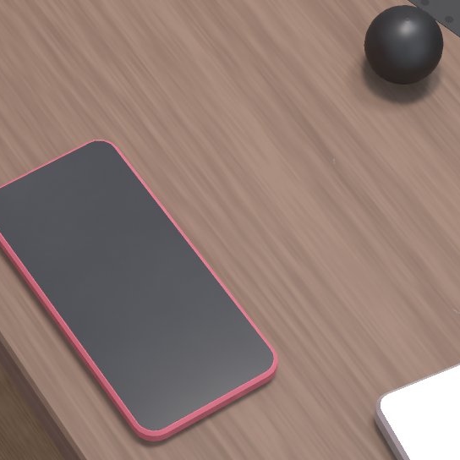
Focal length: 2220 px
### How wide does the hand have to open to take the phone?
approx. 0.078 m

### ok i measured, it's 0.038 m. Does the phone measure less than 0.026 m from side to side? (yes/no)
no

